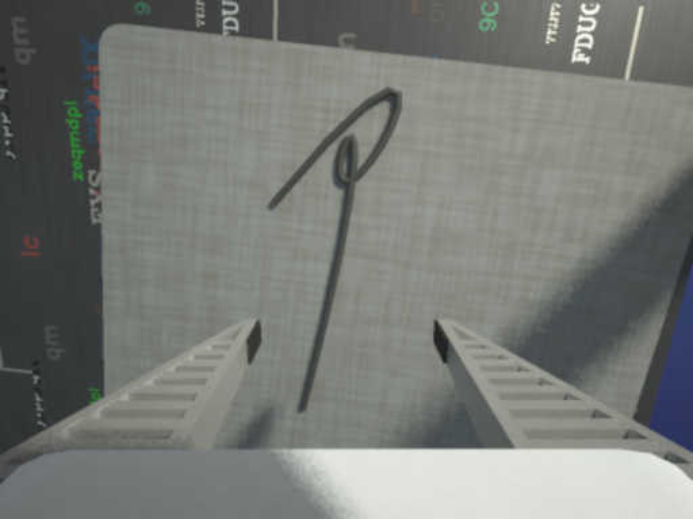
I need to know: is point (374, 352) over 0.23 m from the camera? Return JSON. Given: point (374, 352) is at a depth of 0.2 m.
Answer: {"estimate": false}
